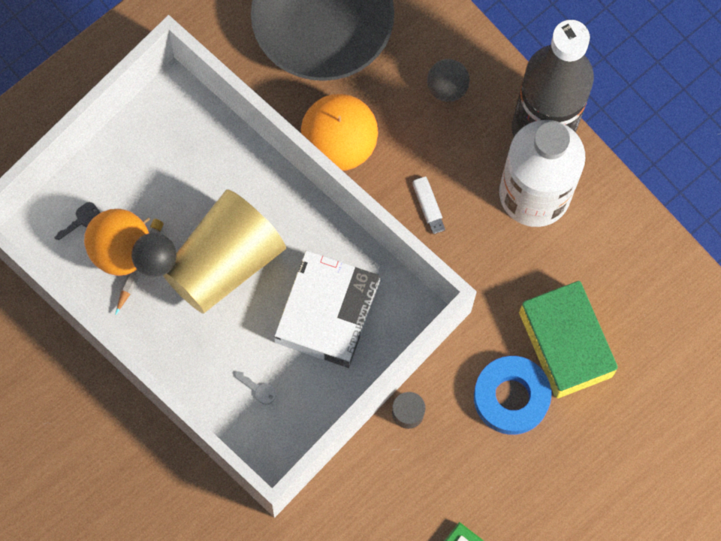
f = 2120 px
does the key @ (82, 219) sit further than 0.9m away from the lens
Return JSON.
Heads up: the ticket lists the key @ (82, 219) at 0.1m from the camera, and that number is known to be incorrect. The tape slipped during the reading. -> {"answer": true}
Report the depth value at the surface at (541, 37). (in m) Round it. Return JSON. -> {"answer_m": 2.8}
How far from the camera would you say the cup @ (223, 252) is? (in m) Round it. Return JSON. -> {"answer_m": 1.9}
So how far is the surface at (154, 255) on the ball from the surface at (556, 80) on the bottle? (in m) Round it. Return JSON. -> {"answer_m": 0.4}
